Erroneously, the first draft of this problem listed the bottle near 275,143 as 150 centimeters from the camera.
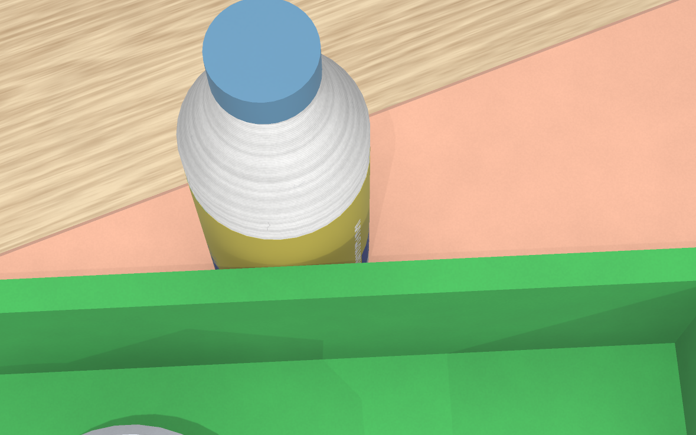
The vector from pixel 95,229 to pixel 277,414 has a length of 9.7 centimeters.
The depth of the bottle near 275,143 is 36.8 centimeters.
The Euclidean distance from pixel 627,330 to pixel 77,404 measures 19.1 centimeters.
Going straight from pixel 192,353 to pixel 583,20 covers 97 centimeters.
